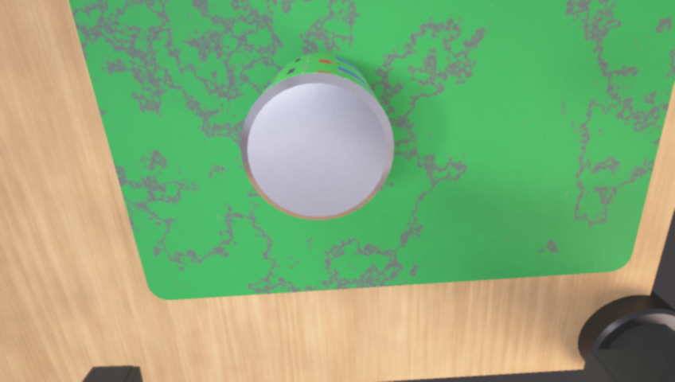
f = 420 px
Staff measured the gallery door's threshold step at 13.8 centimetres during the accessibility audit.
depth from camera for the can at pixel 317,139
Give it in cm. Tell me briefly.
About 19.8 centimetres from the camera.
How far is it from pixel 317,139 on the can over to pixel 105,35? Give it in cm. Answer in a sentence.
That's roughly 18.4 centimetres.
